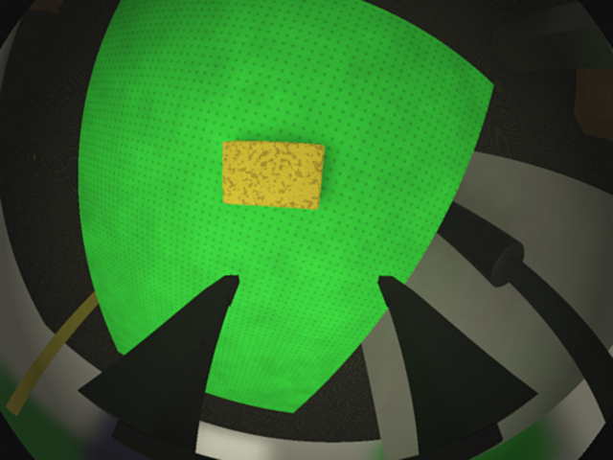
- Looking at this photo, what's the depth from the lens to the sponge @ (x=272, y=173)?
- 193 mm
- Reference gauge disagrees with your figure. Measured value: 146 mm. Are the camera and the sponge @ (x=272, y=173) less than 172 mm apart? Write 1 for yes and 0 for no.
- 1
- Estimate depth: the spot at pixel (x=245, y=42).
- 127 mm
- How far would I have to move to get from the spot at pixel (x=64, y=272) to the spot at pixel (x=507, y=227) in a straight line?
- 2401 mm
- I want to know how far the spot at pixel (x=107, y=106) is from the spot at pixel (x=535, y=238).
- 587 mm
